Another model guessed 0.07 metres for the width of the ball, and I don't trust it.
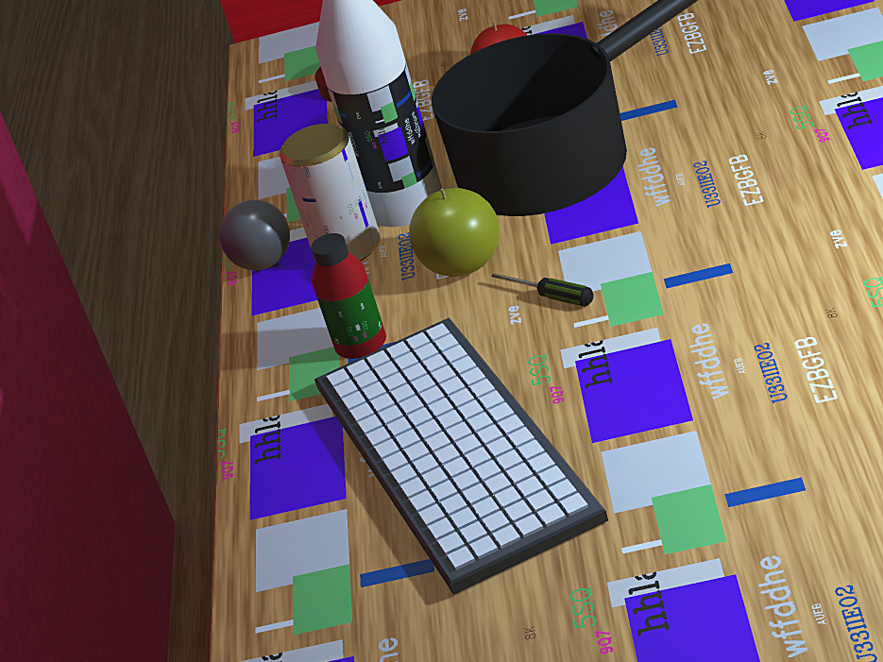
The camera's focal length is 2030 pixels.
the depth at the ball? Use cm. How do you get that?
Actual size ≈ 6.5 cm
Edges: (219, 235), (289, 235)
Size in pixels = 289 - 219 = 70 px
Depth = focal length * actual size / size in pixels = 2030 * 6.5 / 70 = 188.5 cm
